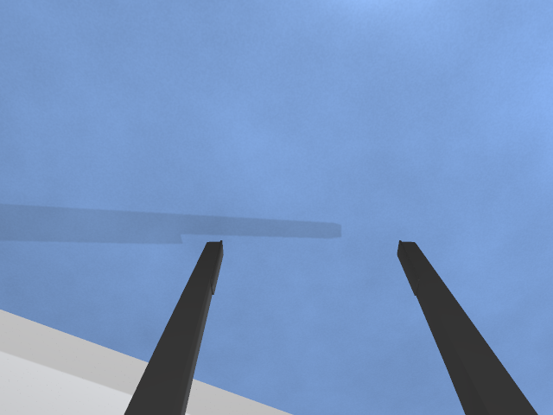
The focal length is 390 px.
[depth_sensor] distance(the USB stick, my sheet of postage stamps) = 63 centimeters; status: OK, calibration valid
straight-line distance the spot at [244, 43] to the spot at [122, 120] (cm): 5.1
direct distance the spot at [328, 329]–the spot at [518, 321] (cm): 9.1
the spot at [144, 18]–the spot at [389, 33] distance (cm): 7.9
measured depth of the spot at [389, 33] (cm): 12.8
